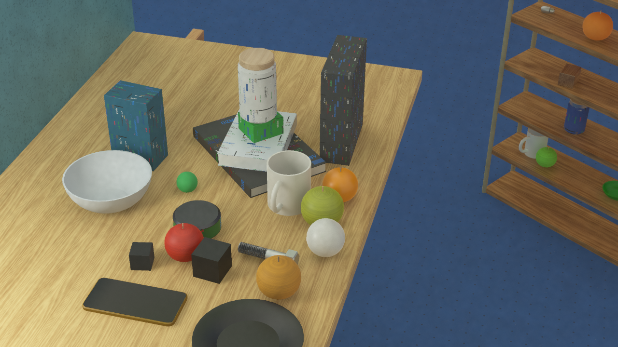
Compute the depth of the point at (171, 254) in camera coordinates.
1.6 m
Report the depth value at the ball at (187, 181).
1.76 m
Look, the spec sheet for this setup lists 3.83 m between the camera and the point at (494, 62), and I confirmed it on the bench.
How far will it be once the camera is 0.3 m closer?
3.53 m
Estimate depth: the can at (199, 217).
1.67 m
